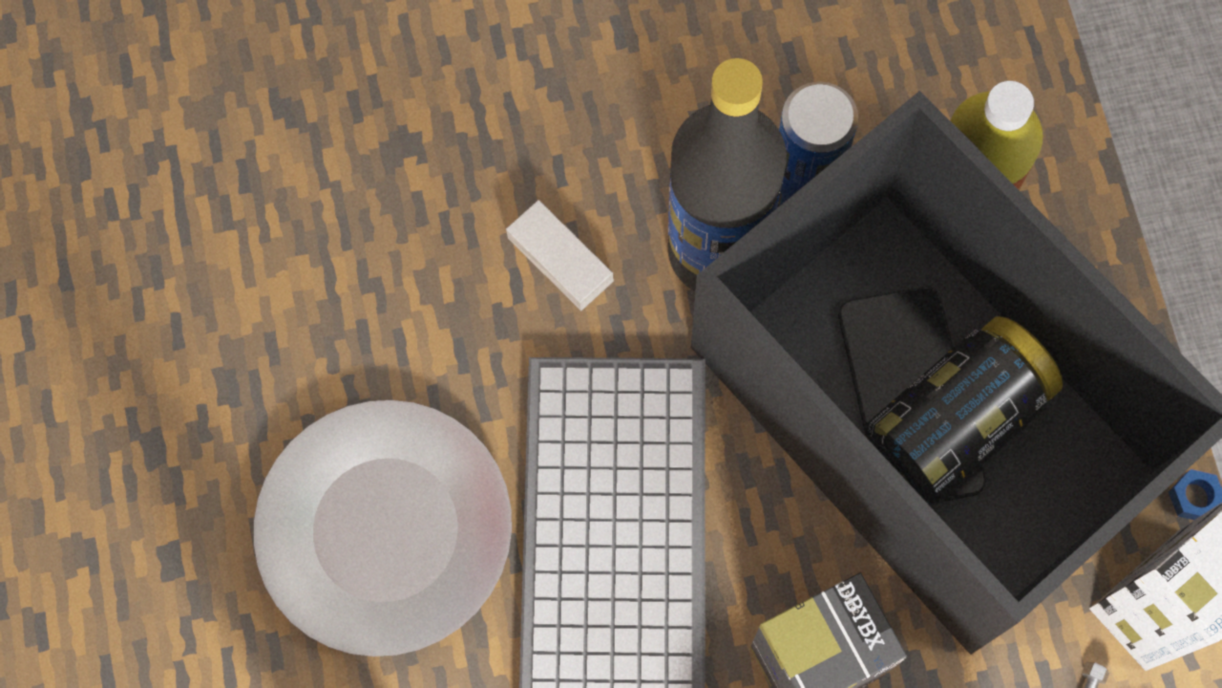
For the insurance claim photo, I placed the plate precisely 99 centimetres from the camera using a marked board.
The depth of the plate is 99 centimetres.
